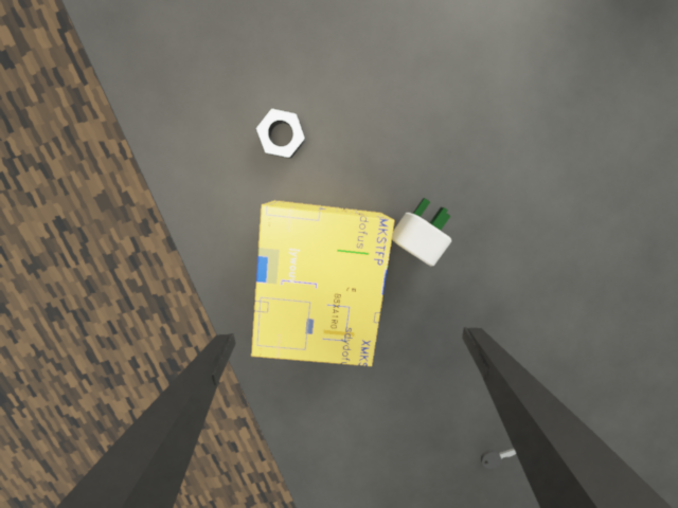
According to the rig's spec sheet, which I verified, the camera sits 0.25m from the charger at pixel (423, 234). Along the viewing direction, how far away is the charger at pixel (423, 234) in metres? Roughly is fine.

Depth: 0.25m.

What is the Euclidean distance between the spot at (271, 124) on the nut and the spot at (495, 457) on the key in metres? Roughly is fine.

I get 0.41m.

